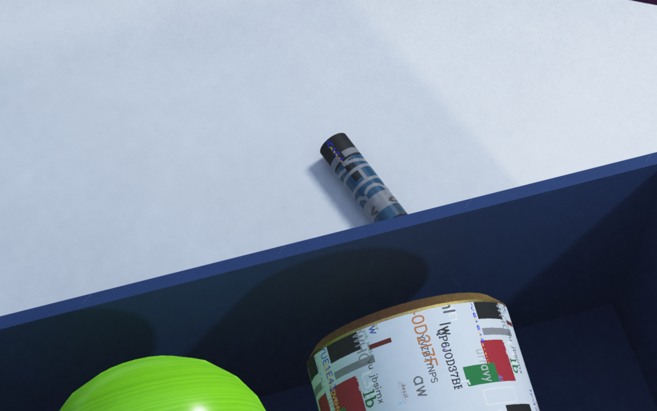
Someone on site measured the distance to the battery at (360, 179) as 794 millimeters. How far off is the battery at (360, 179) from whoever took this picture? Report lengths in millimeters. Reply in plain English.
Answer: No need to estimate: it's 794 millimeters.
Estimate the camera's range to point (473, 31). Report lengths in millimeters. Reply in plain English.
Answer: It's 860 millimeters away.
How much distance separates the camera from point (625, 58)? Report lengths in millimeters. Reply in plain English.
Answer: 853 millimeters from the camera.
